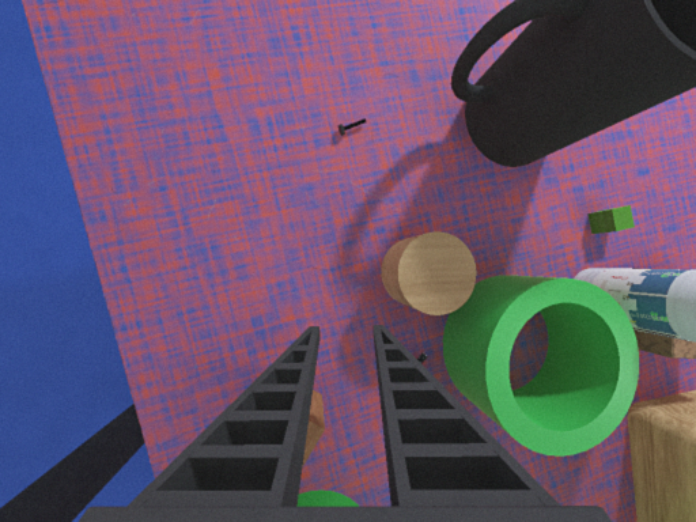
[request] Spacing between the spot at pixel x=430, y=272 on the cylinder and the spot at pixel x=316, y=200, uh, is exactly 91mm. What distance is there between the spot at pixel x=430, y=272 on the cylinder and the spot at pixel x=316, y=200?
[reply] 91mm
